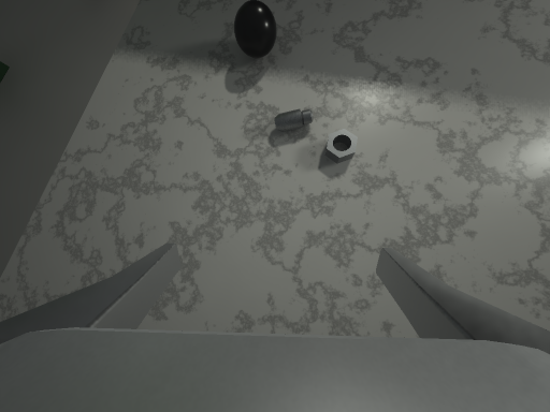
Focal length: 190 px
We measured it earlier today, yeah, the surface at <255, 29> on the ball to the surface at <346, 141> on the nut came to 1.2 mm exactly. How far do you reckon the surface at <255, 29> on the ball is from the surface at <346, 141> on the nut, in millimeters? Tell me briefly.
Roughly 177 mm. The 1.2 mm figure must have the wrong number or unit.
